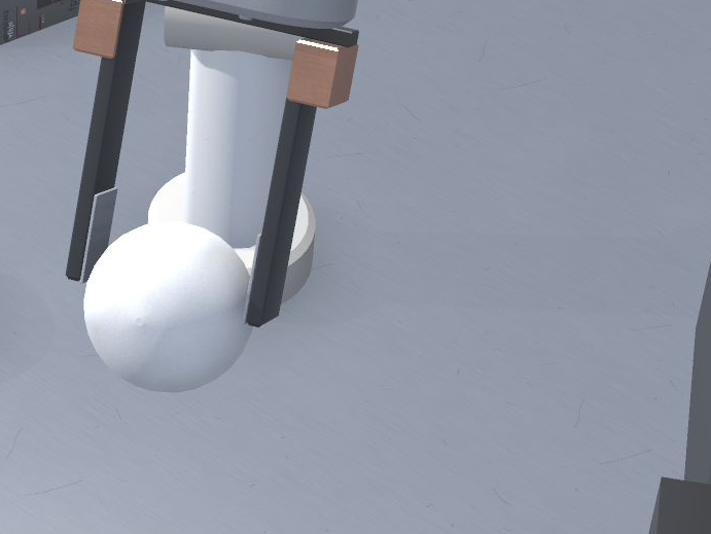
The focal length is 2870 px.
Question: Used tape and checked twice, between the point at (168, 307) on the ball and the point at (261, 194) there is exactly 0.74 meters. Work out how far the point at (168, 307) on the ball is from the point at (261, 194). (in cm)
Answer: 74 centimetres.

